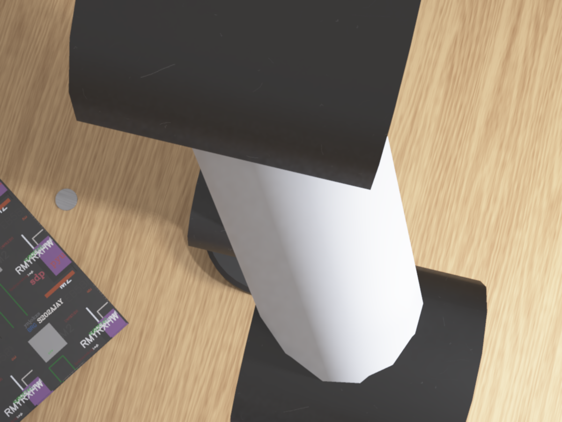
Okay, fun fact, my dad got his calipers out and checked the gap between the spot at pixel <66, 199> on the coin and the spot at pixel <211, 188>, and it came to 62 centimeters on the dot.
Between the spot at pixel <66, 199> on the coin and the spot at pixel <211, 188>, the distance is 62 centimeters.
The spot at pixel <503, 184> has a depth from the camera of 102.1 centimeters.
